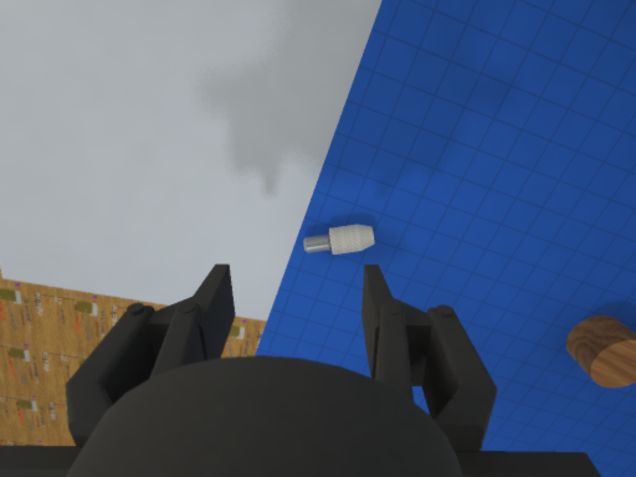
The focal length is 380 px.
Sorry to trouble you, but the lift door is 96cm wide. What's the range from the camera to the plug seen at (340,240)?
18.9cm.
